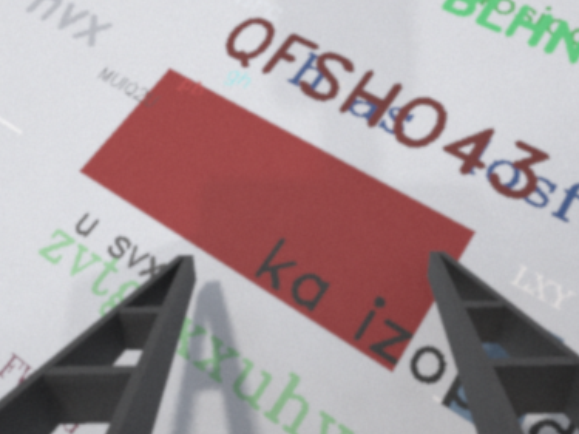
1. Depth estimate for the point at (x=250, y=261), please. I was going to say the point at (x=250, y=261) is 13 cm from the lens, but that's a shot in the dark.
12.2 cm
